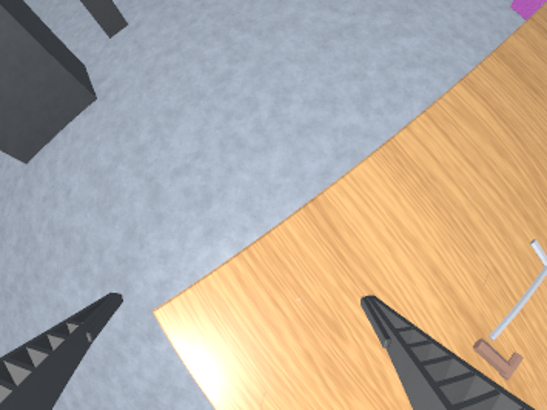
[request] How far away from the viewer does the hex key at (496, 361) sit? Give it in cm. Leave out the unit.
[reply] 14.2
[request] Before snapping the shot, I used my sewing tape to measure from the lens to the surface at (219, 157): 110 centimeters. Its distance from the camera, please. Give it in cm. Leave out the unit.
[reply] 110
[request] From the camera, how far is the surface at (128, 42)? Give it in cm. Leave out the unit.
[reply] 135.6
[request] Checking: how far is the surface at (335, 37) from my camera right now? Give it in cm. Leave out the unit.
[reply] 117
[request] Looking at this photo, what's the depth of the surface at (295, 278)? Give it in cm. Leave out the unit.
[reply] 18.1
